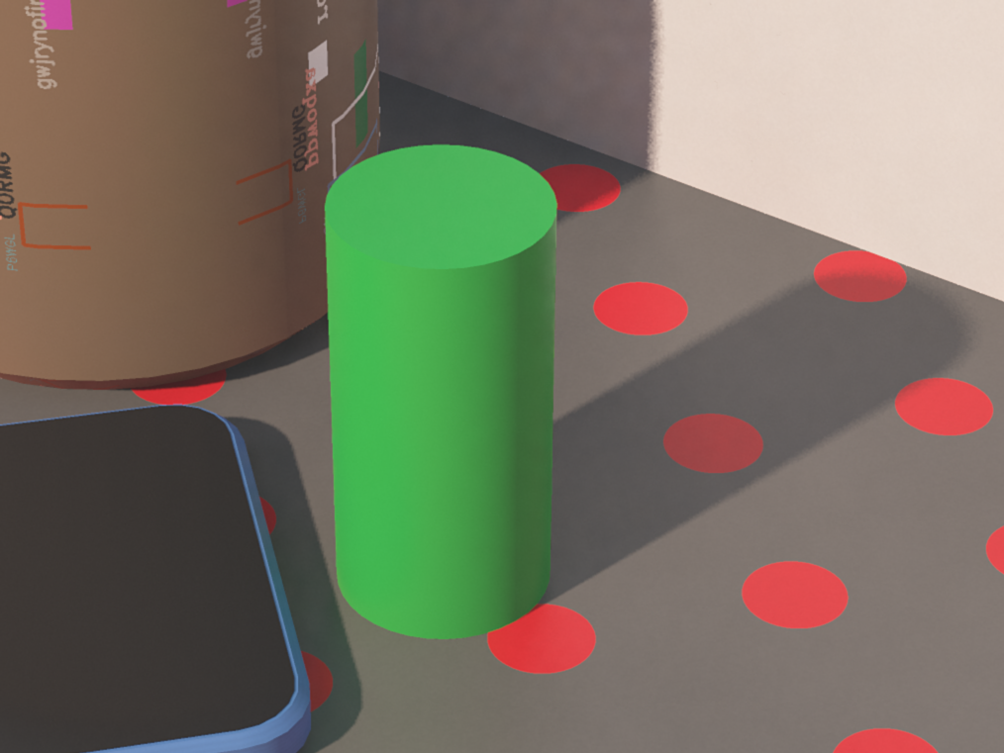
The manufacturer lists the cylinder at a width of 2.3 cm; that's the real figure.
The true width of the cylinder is 2.3 cm.
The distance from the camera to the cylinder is 32.8 cm.
